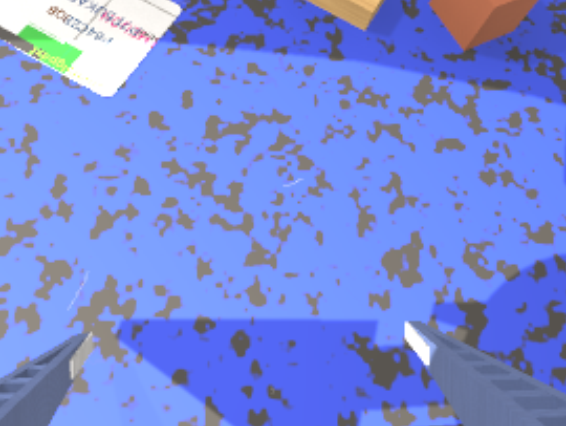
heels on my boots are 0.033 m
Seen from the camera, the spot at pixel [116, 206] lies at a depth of 0.196 m.
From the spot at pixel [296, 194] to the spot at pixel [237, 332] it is 0.055 m.
